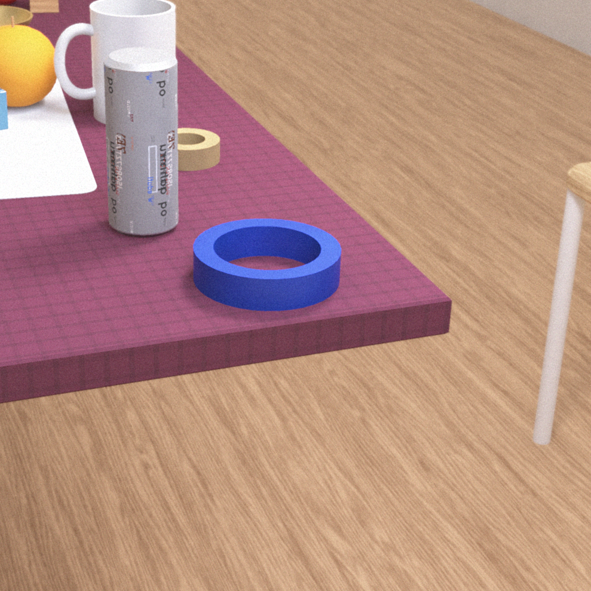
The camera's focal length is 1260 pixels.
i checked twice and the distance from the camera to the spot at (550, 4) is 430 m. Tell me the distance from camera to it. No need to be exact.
It looks closer to 431 centimetres, so I'd double-check that 430 m.

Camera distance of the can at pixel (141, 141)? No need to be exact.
91 centimetres

